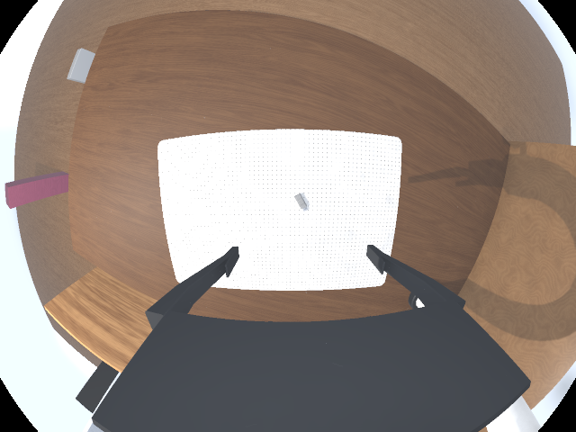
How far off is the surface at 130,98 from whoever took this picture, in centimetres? Looks like 32.3 cm.
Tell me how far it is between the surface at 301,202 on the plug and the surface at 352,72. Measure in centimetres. About 27.8 cm, straight-line.
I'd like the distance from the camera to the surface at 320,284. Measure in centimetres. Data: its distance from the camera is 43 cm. That's given as 43 cm.
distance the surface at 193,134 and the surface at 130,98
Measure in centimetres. I get 21.5 cm.
